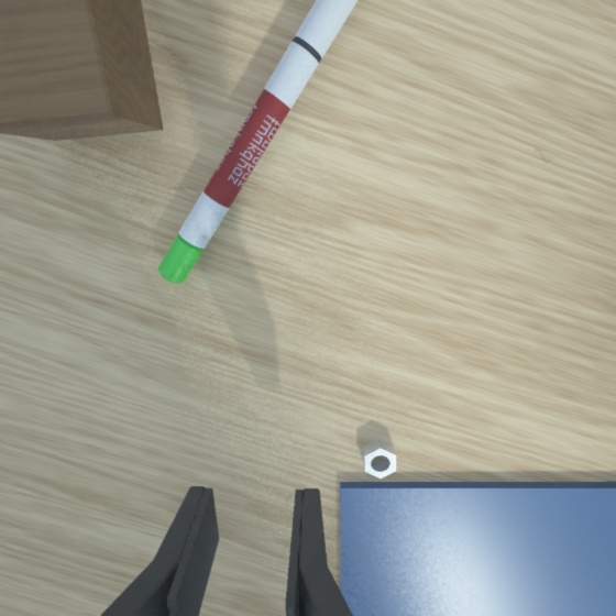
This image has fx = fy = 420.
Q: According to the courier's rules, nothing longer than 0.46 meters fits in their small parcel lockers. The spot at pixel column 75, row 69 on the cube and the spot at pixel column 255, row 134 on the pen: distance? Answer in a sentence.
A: The straight-line distance between the spot at pixel column 75, row 69 on the cube and the spot at pixel column 255, row 134 on the pen is 0.039 meters.
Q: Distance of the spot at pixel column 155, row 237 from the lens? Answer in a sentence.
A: The range from the camera to the spot at pixel column 155, row 237 is 0.119 meters.
